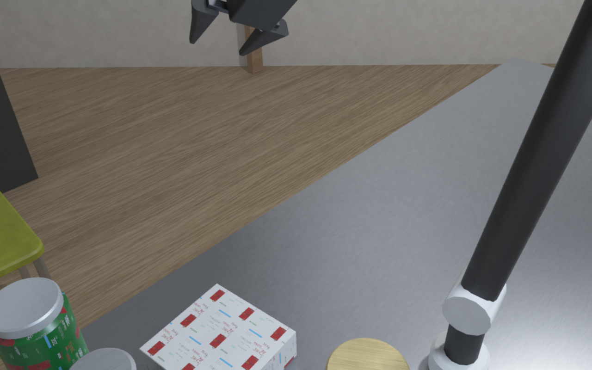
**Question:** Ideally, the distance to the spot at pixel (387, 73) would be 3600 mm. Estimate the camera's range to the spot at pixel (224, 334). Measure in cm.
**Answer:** Approx. 64.5 cm

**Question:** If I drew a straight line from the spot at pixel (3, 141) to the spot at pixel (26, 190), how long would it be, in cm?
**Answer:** Approx. 25.2 cm

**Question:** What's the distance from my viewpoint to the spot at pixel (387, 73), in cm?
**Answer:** Approx. 343 cm

